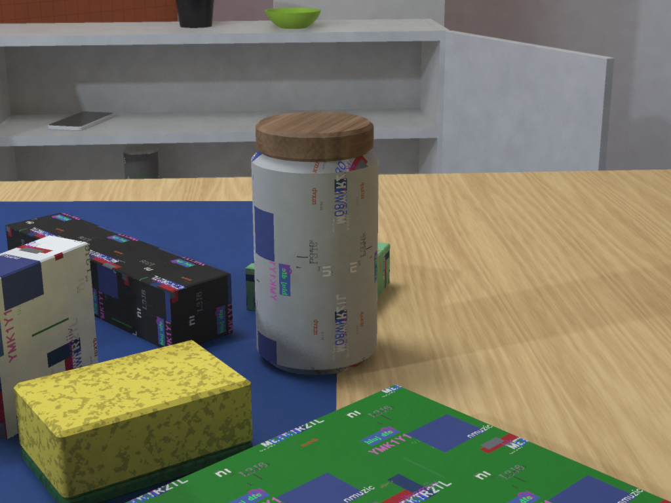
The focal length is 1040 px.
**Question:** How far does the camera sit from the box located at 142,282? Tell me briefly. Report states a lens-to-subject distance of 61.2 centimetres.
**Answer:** 61.2 centimetres, as you mentioned.

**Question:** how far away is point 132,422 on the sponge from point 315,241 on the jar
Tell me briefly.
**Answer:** 14.6 centimetres

